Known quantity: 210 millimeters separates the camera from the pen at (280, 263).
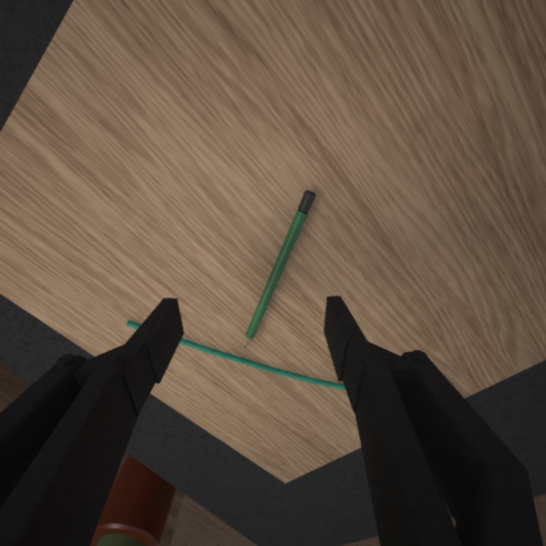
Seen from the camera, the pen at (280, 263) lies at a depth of 210 millimeters.
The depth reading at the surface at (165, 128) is 179 millimeters.
